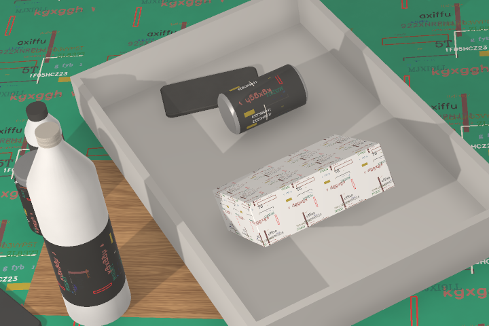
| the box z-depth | 5.8ft |
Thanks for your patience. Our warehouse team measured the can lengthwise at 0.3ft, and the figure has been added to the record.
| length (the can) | 0.3ft |
